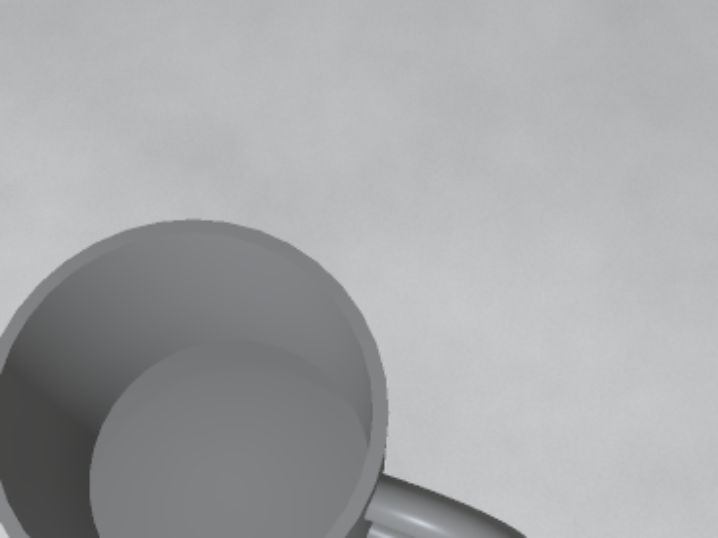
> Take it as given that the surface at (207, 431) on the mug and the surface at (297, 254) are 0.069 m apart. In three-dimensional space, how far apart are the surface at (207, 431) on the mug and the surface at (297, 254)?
0.069 m
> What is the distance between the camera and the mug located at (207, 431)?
0.227 m
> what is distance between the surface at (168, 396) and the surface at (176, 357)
0.01 m
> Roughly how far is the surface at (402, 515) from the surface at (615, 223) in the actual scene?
0.111 m
